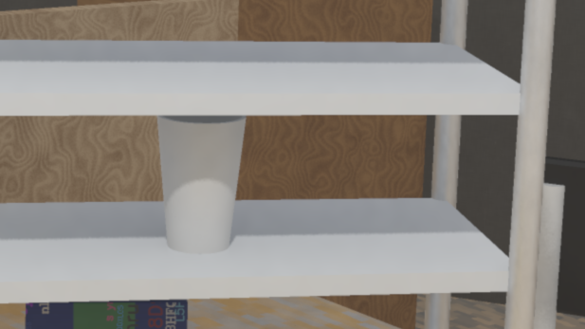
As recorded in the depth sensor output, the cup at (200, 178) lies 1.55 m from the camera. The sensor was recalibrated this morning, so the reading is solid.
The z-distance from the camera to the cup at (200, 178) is 1.55 m.
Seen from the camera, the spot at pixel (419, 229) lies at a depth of 1.67 m.
